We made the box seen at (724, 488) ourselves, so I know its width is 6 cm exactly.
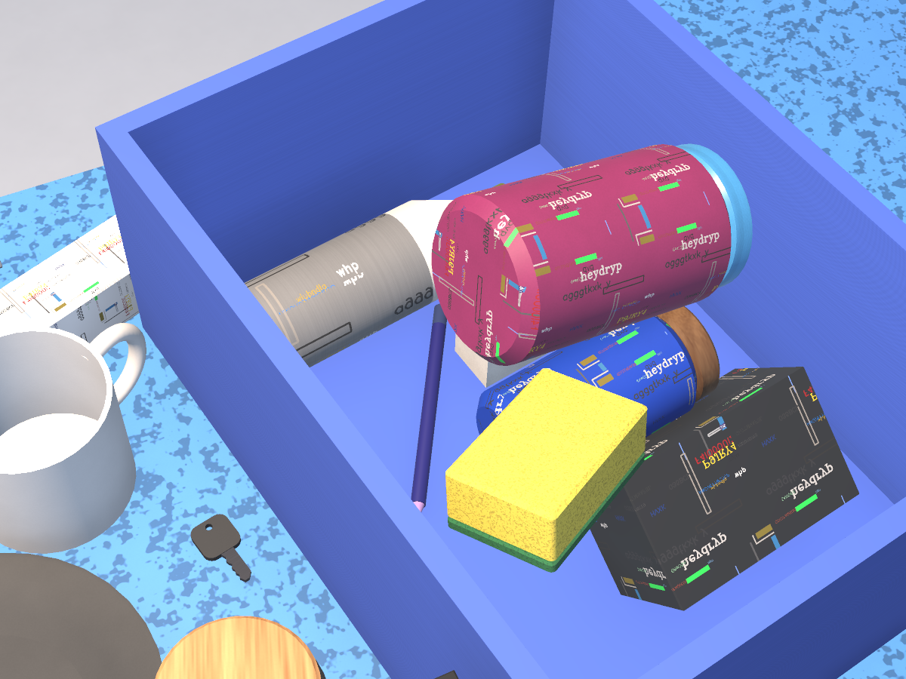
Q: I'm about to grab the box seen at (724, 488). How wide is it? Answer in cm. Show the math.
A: Actual span = 6.0 cm (given)
No estimate is needed, so the answer is 6.0 cm.
